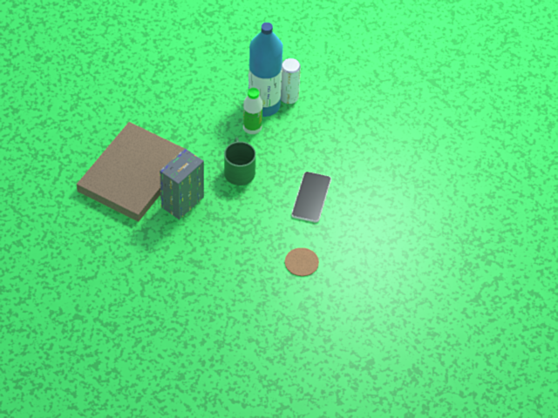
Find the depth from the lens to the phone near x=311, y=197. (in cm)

The range from the camera to the phone near x=311, y=197 is 455cm.

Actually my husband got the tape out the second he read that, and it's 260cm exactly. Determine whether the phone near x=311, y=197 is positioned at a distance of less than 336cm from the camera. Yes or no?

yes

